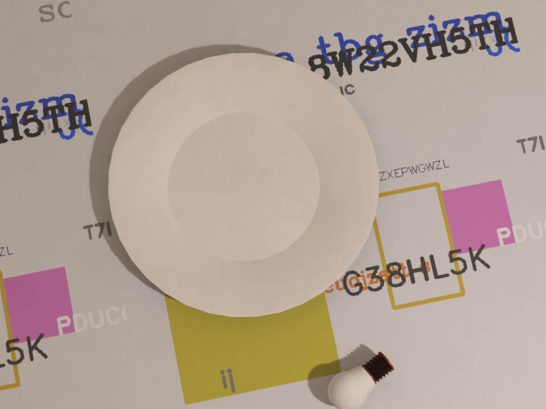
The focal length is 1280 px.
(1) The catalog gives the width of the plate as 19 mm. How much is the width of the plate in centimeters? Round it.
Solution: 19 mm can't be right. It looks like about 19 cm.
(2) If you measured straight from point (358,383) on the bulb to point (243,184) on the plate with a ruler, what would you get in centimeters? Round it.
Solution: 17 cm
